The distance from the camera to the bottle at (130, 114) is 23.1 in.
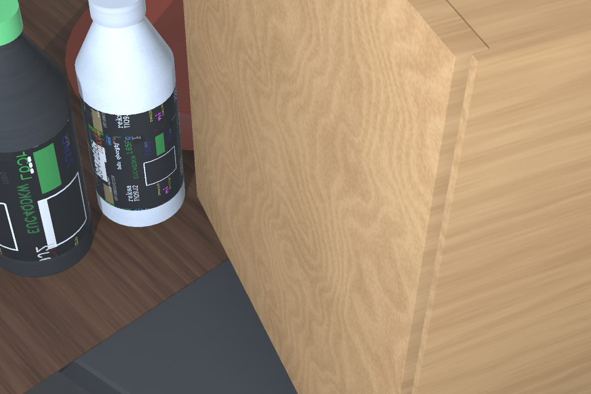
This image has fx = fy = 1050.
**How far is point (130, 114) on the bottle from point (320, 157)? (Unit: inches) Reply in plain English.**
Measured point to point, point (130, 114) on the bottle and point (320, 157) are 7.6 in apart.

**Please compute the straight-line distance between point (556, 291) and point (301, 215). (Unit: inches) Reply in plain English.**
Measured point to point, point (556, 291) and point (301, 215) are 4.8 in apart.

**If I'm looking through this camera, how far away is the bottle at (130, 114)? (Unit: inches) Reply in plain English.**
The range from the camera to the bottle at (130, 114) is 23.1 in.

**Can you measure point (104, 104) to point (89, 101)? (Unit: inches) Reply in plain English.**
The straight-line distance between point (104, 104) and point (89, 101) is 0.4 in.

